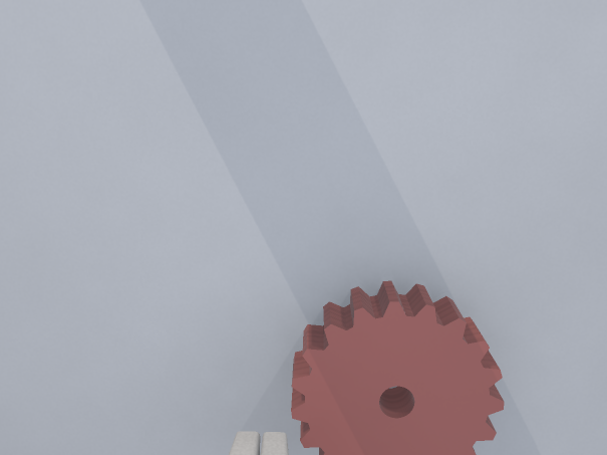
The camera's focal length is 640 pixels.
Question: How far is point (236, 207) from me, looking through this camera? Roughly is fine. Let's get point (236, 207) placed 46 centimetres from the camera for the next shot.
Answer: The range from the camera to point (236, 207) is 16 centimetres.

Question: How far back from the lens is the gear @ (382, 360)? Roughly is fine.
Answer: The camera depth at the gear @ (382, 360) is 15 centimetres.

